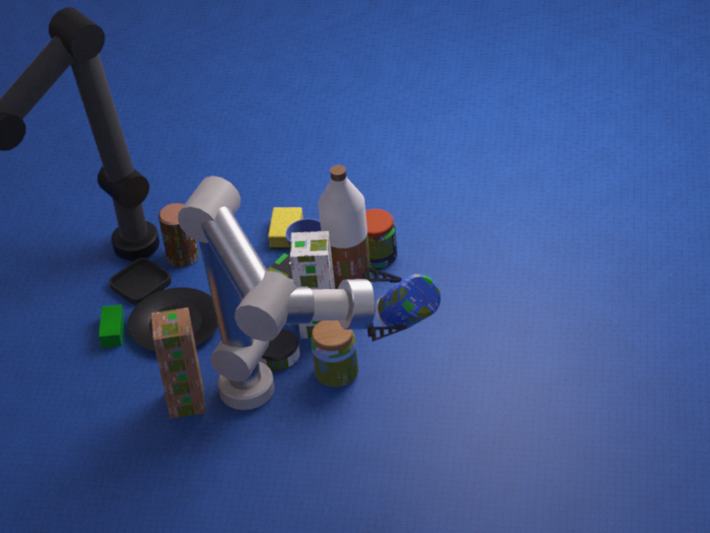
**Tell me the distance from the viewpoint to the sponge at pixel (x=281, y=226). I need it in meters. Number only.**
3.44

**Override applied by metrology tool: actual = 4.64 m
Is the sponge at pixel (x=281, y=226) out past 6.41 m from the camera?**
no

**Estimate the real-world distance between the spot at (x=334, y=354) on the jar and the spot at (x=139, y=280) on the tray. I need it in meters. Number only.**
0.71

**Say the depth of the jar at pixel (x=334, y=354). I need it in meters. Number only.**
4.15

